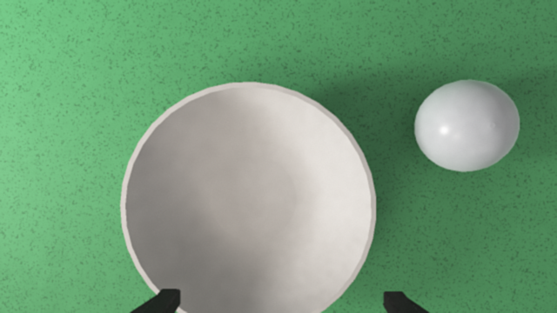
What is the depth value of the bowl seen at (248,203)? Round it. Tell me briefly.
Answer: Estimated at 0.24 meters.
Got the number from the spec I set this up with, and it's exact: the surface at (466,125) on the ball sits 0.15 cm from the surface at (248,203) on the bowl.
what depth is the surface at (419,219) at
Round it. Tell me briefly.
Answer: Roughly 0.24 meters.
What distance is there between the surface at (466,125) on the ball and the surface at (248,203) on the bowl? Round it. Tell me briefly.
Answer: It looks closer to 0.15 meters, so I'd double-check that 0.15 cm.
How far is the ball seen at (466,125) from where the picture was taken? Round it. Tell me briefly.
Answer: 0.18 meters.
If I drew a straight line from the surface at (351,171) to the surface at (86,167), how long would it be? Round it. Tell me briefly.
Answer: ~0.19 meters
